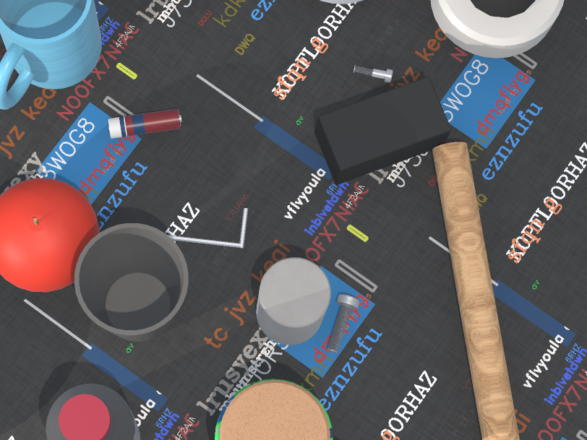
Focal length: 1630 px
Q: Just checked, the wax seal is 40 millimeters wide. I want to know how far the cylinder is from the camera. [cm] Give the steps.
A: Actual size ≈ 4.5 cm
Edges: (258, 295), (327, 306)
Apparent size = sqrt((327 - 258)^2 + (306 - 295)^2) = 70 px
Distance from the camera = focal length * actual size / apparent size = 1630 * 4.5 / 70 = 104.8 cm
